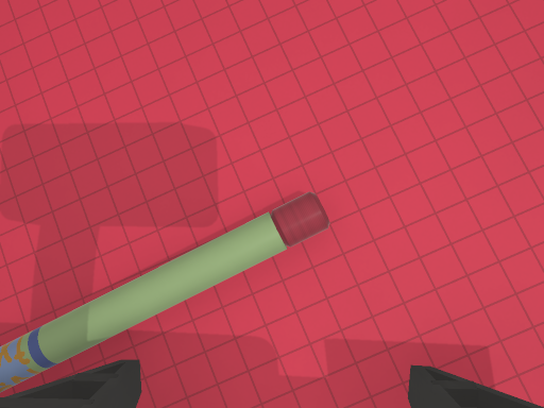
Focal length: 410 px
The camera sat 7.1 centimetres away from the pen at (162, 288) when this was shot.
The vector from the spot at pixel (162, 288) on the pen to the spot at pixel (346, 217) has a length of 3.6 centimetres.
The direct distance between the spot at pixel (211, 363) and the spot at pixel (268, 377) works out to 1.1 centimetres.
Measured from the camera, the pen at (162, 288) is 7.1 centimetres away.
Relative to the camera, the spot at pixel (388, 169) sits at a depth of 7.8 centimetres.
